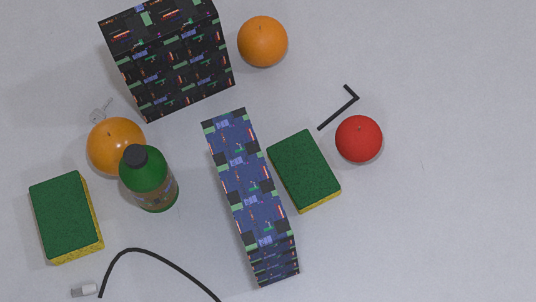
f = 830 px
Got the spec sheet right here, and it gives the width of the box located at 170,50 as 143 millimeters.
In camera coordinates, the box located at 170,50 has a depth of 1089 millimeters.
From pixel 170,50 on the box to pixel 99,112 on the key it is 214 millimeters.
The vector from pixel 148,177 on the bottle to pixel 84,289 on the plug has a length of 187 millimeters.
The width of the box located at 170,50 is 143 millimeters.
